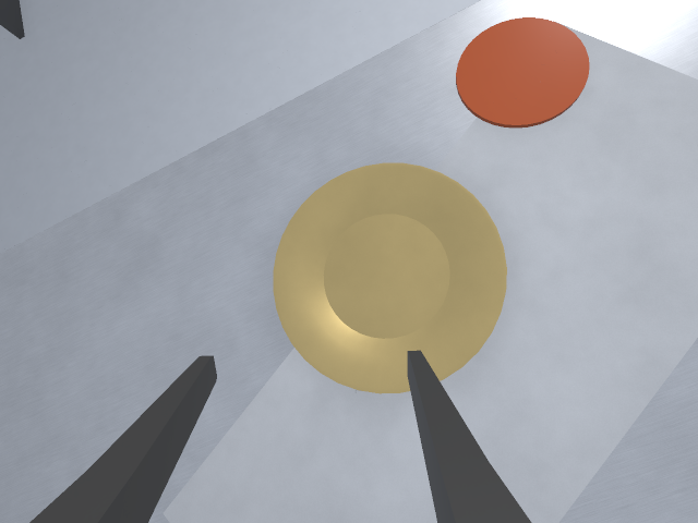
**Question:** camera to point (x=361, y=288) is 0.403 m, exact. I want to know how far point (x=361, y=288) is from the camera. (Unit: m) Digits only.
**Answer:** 0.403

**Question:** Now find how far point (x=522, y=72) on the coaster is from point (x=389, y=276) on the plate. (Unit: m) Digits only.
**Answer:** 0.263

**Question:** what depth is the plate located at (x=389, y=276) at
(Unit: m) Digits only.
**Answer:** 0.399

